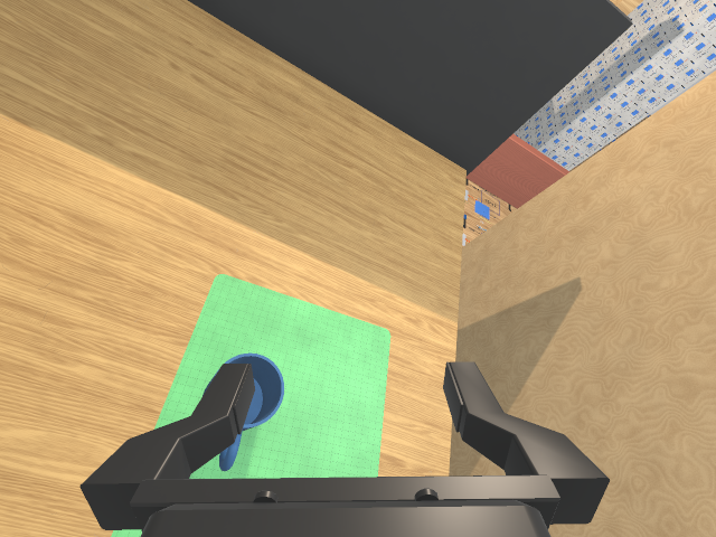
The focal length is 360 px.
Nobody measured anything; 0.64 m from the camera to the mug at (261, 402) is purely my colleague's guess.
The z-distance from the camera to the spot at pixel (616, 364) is 0.567 m.
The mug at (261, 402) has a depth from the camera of 0.439 m.
